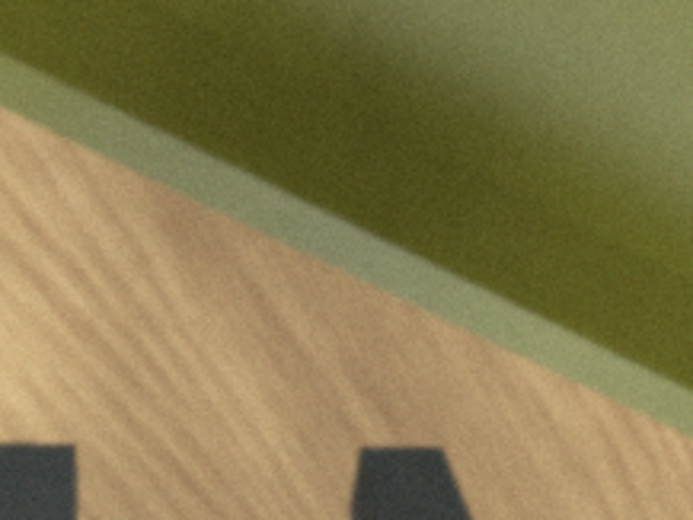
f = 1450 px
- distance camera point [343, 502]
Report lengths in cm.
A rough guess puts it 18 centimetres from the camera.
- 23.4 centimetres
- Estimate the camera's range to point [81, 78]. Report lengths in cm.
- 14.7 centimetres
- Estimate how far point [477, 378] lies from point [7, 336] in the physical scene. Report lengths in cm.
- 6.8 centimetres
